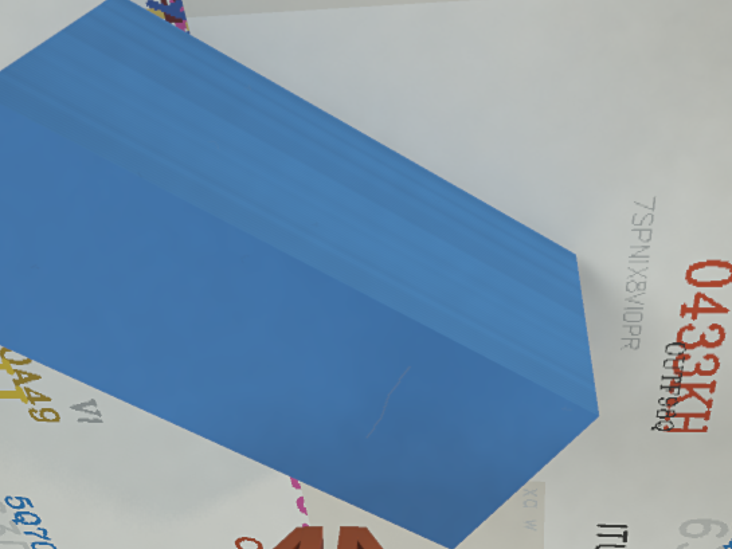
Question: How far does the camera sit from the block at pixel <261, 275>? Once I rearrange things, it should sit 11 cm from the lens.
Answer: about 10.6 cm

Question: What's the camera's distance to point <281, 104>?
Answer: about 13.1 cm

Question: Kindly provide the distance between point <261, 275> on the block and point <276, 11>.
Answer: about 4.9 cm

